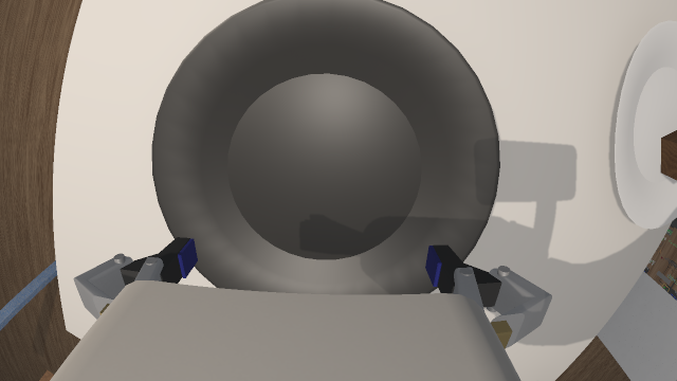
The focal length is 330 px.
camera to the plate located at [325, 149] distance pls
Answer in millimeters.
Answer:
216 mm.
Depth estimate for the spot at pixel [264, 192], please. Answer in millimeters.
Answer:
227 mm.
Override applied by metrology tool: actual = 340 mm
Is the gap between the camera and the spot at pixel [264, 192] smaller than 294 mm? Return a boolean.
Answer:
False
